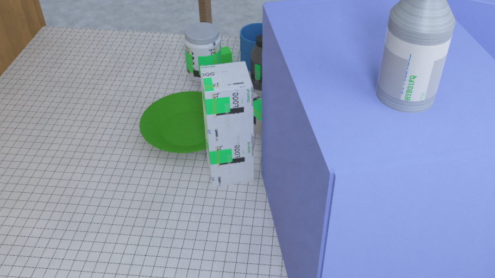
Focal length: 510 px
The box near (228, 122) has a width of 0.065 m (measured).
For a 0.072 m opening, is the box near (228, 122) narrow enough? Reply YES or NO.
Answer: YES
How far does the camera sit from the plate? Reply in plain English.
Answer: 0.868 m from the camera.
